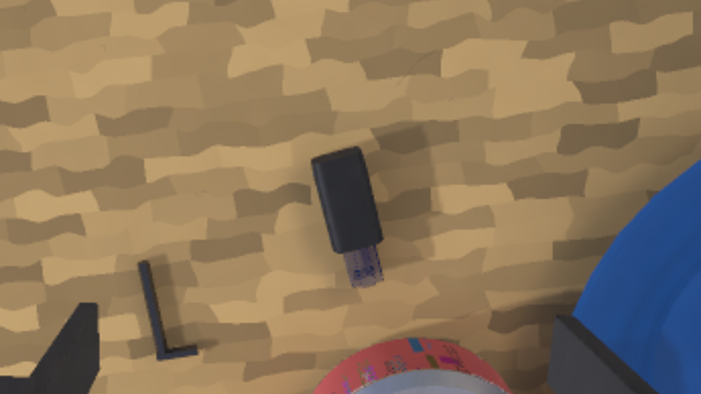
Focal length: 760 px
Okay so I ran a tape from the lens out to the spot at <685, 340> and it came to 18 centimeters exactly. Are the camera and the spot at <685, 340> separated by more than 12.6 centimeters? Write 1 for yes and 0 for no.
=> 1
